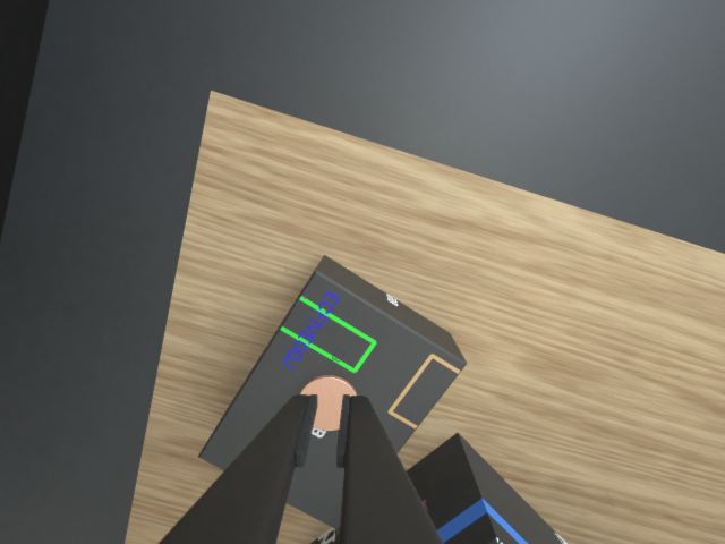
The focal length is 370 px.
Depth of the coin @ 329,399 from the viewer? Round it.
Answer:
14 cm
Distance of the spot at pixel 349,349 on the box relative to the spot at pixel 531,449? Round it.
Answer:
11 cm
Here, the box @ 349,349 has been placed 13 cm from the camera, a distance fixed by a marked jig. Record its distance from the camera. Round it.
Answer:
13 cm
